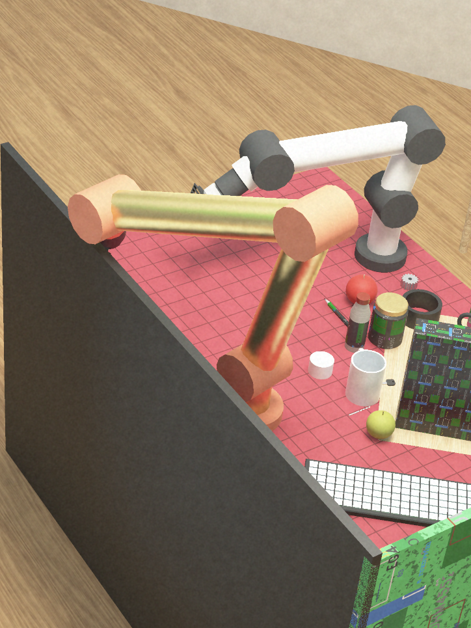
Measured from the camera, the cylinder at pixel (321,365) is 3.14 m away.
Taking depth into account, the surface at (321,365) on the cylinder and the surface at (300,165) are 0.46 m apart.
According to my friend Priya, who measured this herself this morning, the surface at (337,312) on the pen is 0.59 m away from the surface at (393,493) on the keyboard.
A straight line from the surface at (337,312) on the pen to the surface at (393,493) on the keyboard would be 0.59 m long.
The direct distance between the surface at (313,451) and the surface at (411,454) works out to 0.21 m.
